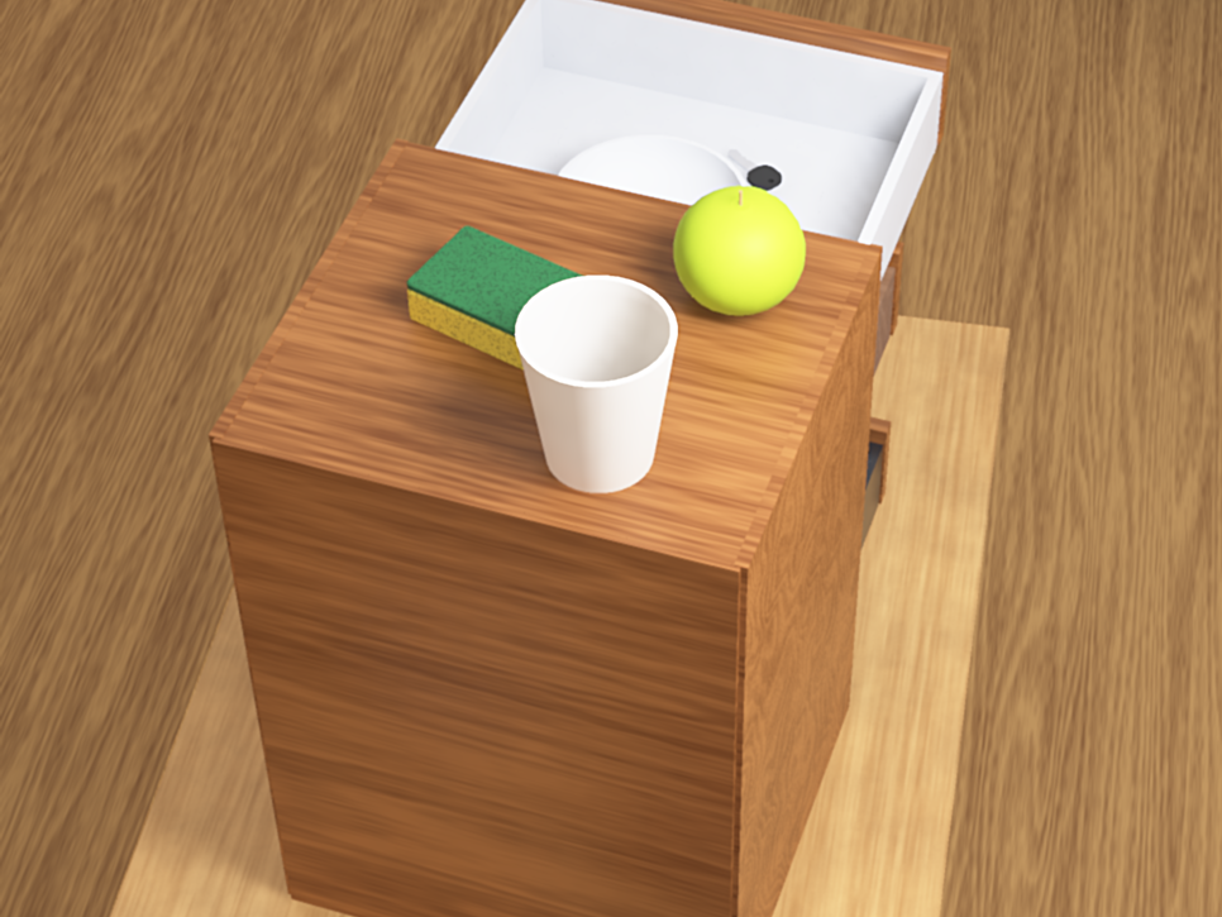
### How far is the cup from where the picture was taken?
1.57m.

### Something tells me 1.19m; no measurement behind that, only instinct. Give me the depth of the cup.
It's roughly 1.57m from the lens.

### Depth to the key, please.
It's about 1.89m away.

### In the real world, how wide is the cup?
I'd estimate 0.08m.

